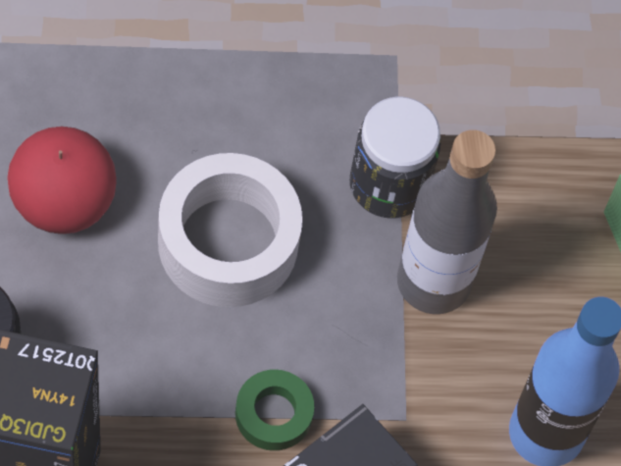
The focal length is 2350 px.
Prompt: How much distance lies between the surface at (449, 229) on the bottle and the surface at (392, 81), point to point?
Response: approximately 25 cm

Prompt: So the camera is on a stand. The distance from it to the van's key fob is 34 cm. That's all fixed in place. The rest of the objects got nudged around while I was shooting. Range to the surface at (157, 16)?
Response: approximately 289 cm

